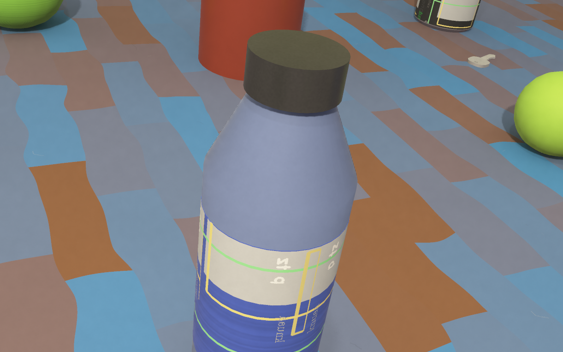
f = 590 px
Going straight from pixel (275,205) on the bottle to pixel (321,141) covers 23 millimeters.
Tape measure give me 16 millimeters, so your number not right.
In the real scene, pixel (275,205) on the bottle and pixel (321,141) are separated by 16 millimeters, point to point.
